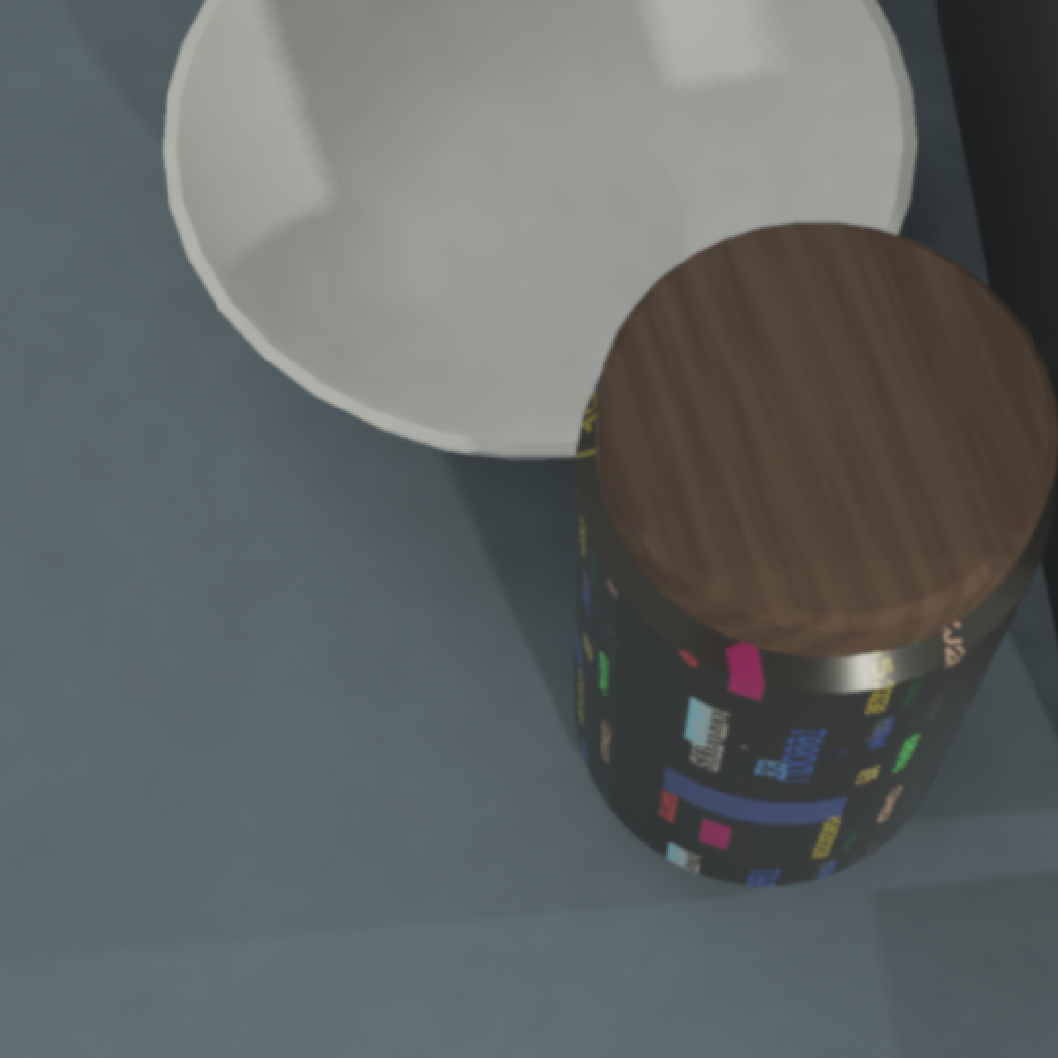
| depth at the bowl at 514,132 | 523 mm |
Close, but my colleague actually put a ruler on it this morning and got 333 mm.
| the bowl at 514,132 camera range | 333 mm |
